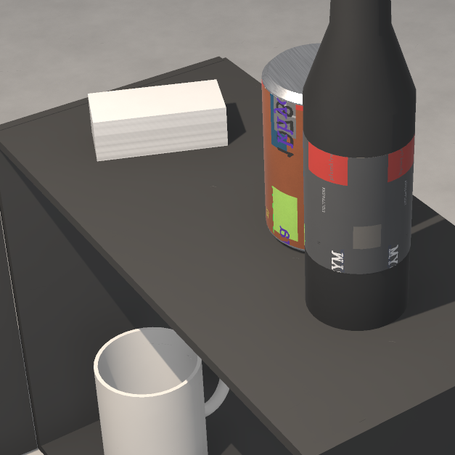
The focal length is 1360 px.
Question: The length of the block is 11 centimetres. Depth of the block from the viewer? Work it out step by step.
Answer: Real size = 11.0 cm (from the question)
Endpoints: (92, 127), (226, 112)
Size in the image = √((226 - 92)² + (127 - 112)²) = 135 px
Distance from the camera = focal length · real size / size in the image = 1360 · 11.0 / 135 = 110.8 cm
